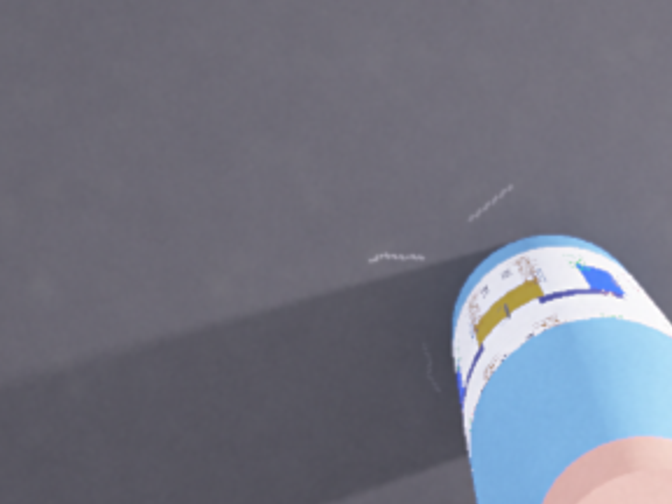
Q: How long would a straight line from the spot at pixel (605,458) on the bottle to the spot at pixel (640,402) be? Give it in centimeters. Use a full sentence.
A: Going straight from the spot at pixel (605,458) on the bottle to the spot at pixel (640,402) covers 1.8 centimetres.
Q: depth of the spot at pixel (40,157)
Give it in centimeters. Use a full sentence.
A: The spot at pixel (40,157) is at a depth of 29.9 centimetres.
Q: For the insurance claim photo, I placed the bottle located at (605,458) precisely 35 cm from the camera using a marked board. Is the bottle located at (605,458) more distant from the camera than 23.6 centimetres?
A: yes
